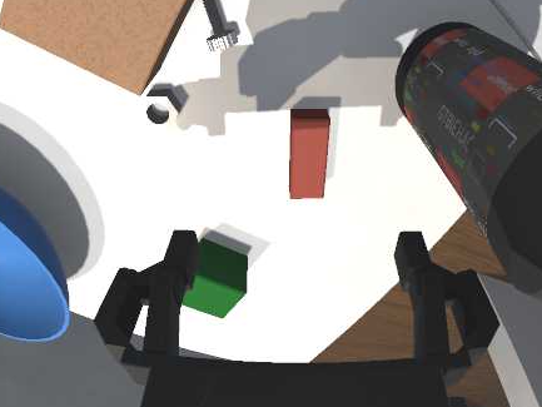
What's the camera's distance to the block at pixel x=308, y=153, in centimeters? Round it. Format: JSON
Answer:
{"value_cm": 20}
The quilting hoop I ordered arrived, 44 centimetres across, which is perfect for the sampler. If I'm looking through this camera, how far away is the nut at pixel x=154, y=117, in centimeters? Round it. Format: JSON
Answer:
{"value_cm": 19}
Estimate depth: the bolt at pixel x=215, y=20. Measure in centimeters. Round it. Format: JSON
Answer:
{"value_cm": 16}
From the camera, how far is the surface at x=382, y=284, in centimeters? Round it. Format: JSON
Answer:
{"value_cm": 29}
